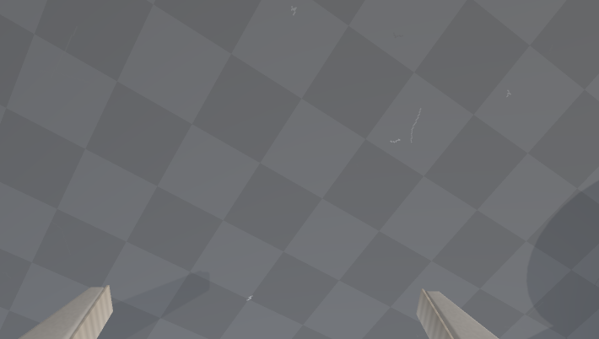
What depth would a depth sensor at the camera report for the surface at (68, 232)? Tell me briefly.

Relative to the camera, the surface at (68, 232) sits at a depth of 13.9 centimetres.

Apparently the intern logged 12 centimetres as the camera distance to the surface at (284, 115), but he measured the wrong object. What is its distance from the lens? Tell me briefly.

The distance from the camera to the surface at (284, 115) is 13 centimetres.

